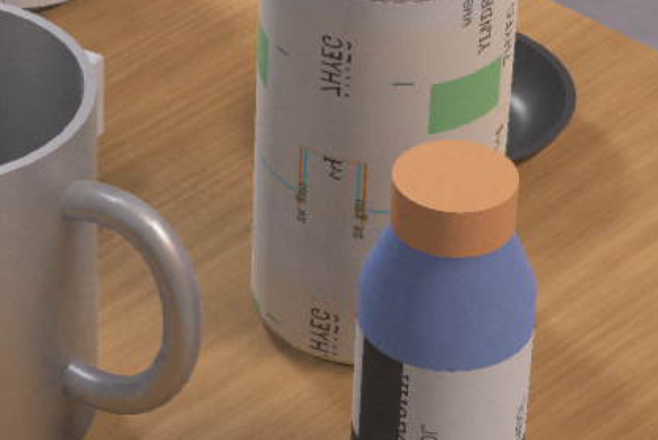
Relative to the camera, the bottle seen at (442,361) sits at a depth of 84.3 centimeters.
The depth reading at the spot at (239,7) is 108.8 centimeters.
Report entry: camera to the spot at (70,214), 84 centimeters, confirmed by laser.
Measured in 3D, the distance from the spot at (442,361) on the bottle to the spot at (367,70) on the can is 8.2 centimeters.
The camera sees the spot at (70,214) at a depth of 84 centimeters.
